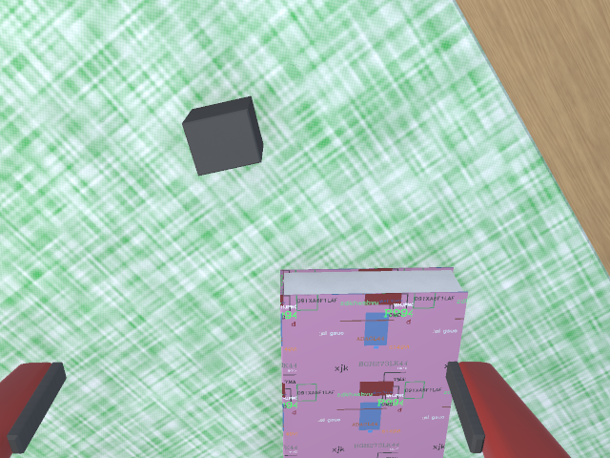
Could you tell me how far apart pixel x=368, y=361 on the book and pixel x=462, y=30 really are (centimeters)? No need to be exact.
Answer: Around 23 cm.
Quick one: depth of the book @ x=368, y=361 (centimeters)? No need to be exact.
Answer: It's about 38 cm away.
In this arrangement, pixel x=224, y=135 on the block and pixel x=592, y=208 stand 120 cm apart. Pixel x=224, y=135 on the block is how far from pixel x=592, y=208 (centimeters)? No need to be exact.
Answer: I'll go with the given 120 cm.
